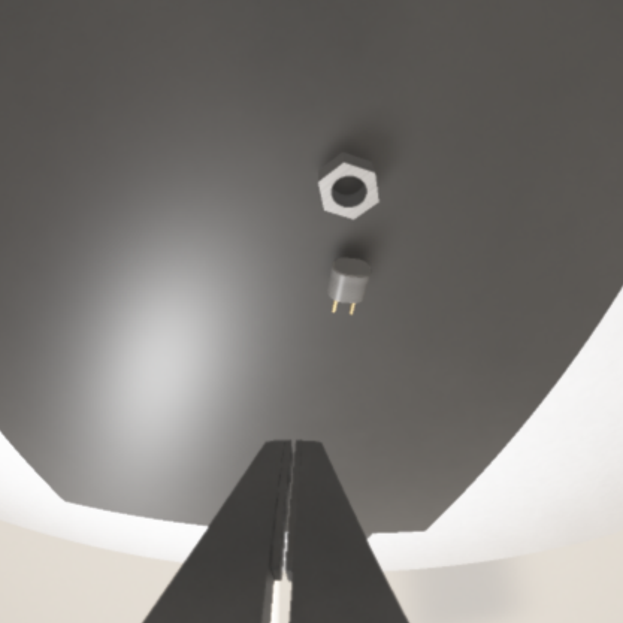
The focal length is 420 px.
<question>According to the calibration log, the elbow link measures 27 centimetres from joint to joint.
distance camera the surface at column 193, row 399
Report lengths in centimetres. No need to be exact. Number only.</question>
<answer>40</answer>
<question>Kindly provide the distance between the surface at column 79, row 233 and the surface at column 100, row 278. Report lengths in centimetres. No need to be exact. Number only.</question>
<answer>4</answer>
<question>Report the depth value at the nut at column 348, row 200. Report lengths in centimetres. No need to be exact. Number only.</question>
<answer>24</answer>
